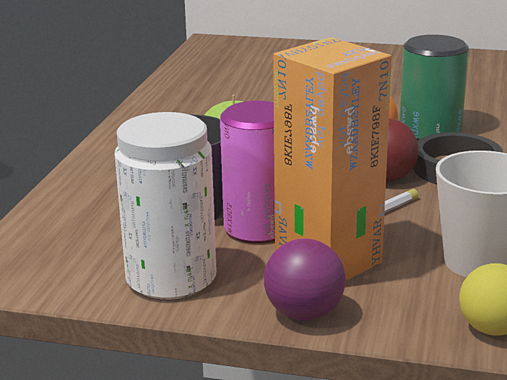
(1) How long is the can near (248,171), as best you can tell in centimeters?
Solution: 13.2 cm
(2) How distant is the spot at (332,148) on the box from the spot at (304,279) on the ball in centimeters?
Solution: 10.9 cm
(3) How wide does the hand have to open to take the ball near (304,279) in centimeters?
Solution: 6.4 cm
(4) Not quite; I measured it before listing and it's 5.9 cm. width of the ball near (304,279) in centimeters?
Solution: 5.9 cm
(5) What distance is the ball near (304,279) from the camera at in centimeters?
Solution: 69 cm
